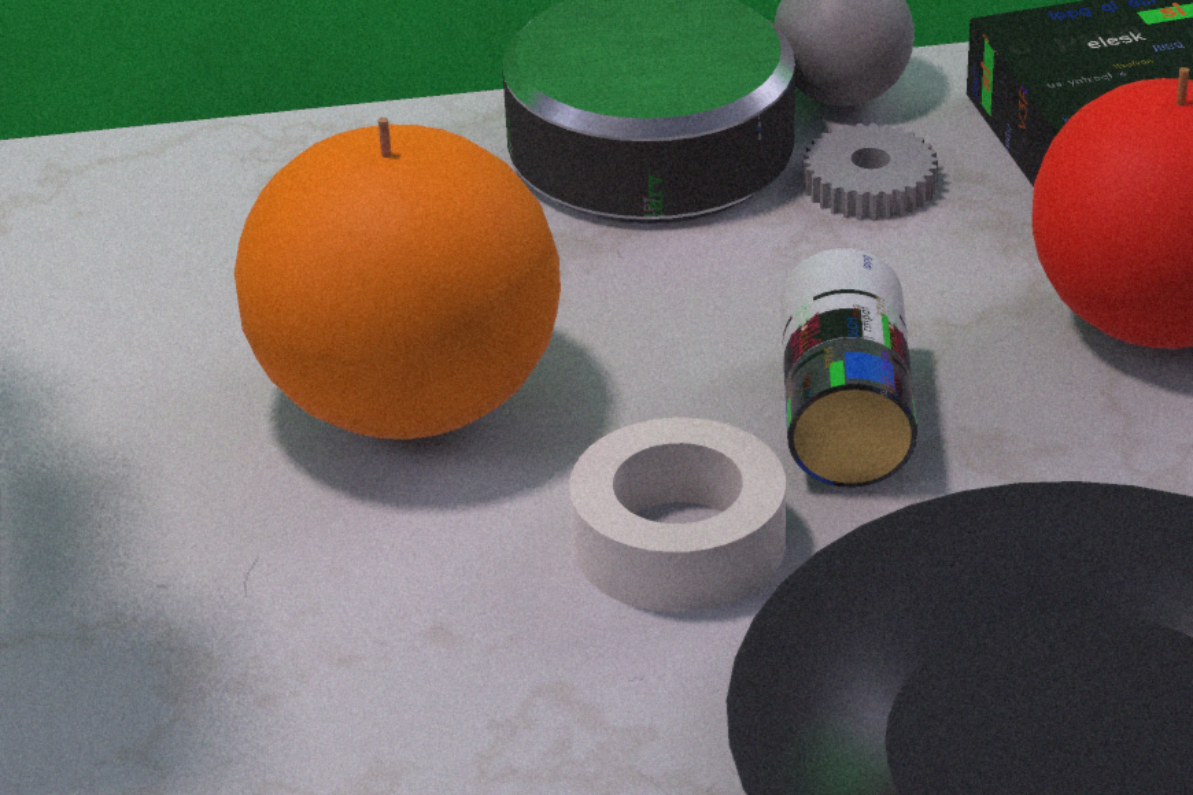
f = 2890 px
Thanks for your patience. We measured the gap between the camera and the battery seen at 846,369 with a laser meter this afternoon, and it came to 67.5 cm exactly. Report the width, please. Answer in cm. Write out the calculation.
Depth ≈ 67.5 cm, as given
Edge pixels: (784, 371), (909, 364)
Size in the image = √((909 - 784)² + (371 - 364)²) = 125 px
True size = depth × size in the image / focal length = 67.5 × 125 / 2890 = 2.9 cm
